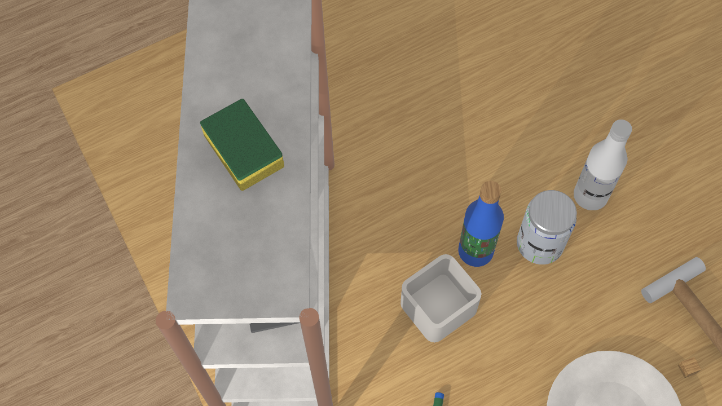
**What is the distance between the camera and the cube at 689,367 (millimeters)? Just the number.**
1513

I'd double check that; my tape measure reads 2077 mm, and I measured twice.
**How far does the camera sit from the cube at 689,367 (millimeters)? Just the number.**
2077

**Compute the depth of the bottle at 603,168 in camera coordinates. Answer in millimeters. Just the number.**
2097

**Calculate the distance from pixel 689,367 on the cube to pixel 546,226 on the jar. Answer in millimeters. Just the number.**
434

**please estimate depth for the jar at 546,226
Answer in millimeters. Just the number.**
2056

